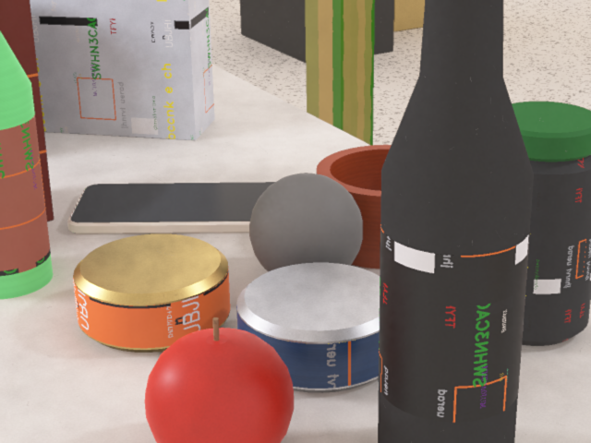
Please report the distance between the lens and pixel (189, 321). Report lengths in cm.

Somewhere near 58.9cm.

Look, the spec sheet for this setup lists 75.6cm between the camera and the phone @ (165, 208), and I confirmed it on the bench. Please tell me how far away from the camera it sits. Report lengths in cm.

According to the information above, 75.6cm.

